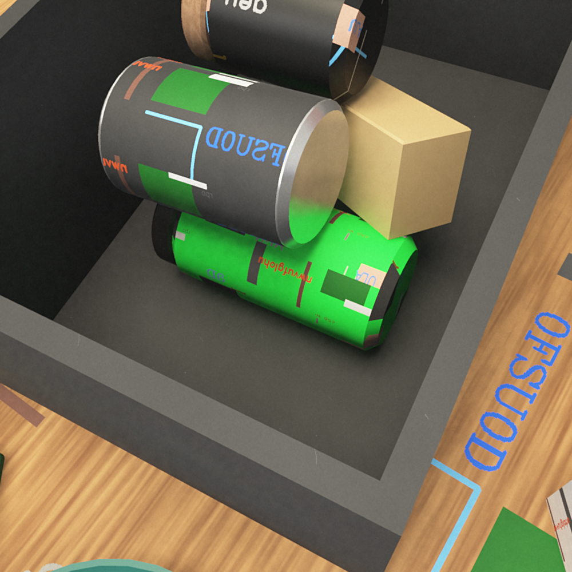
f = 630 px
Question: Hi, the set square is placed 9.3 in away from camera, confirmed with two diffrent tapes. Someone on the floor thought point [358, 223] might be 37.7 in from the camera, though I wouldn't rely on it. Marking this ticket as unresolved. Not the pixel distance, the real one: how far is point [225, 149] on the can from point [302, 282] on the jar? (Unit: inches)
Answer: 3.5 in

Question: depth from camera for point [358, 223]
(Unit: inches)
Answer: 13.8 in

